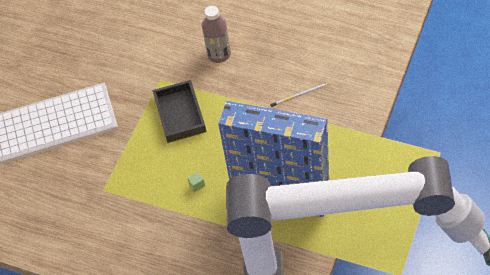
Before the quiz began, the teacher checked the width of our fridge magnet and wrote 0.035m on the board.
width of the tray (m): 0.1
